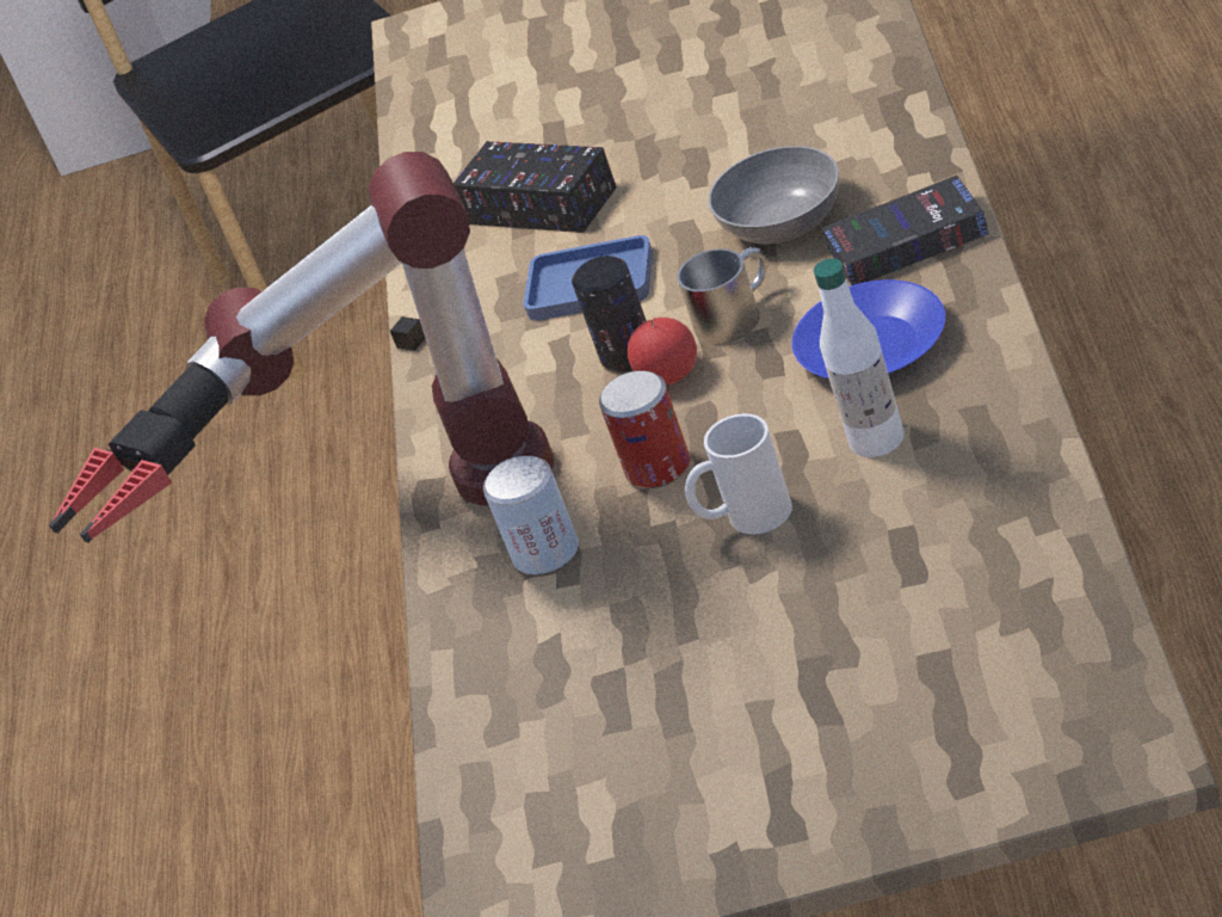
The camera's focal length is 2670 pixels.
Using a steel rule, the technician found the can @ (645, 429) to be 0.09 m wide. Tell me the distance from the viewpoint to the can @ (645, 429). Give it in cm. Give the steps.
True size = 9.0 cm (as stated)
Edge pixels: (613, 440), (677, 418)
Size in the image = √((677 − 613)² + (440 − 418)²) = 68 px
Distance = focal length × true size / size in the image = 2670 × 9.0 / 68 = 353.4 cm
